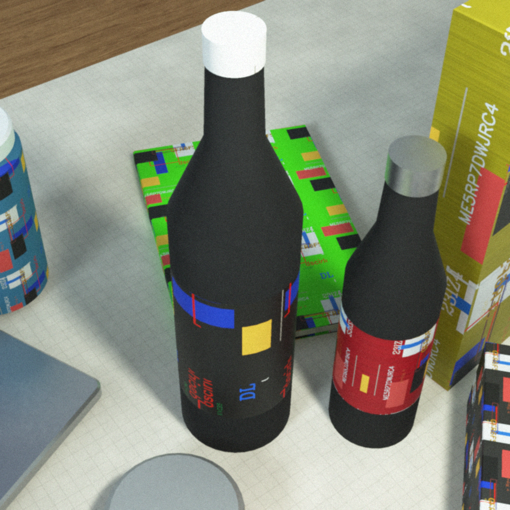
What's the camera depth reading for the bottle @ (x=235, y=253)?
18.9 inches

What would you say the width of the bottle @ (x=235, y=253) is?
2.9 inches

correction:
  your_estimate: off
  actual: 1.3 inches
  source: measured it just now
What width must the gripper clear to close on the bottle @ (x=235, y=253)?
1.3 inches

